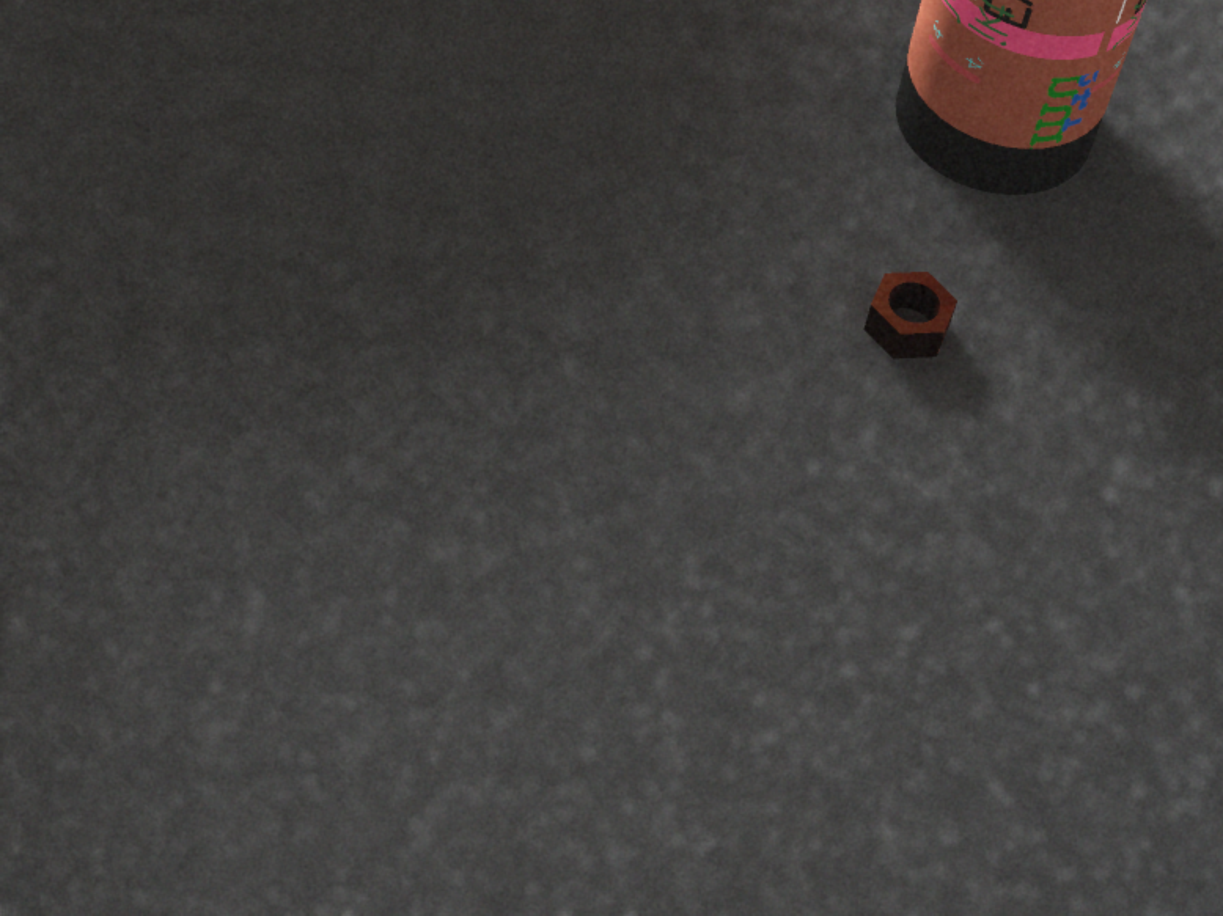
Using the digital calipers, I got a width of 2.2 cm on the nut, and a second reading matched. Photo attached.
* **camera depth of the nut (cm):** 63.8
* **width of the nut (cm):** 2.2
